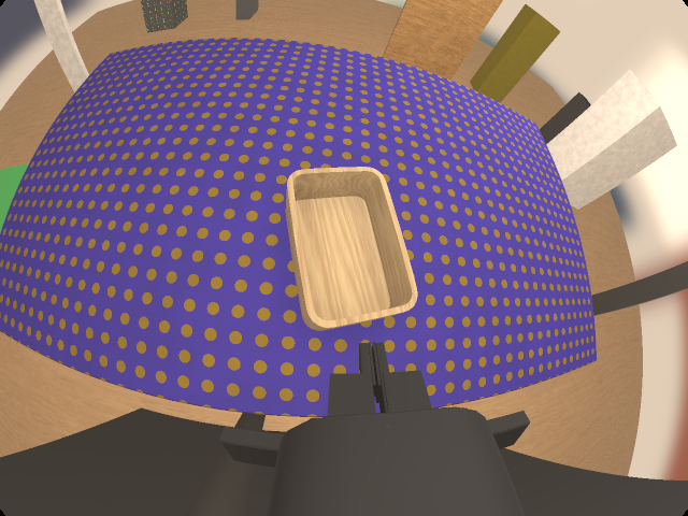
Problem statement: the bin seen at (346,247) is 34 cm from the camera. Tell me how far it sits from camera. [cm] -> The camera is 34 cm from the bin seen at (346,247).
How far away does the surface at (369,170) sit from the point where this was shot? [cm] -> 31.3 cm.
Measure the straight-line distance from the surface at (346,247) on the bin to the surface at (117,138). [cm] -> 45.1 cm
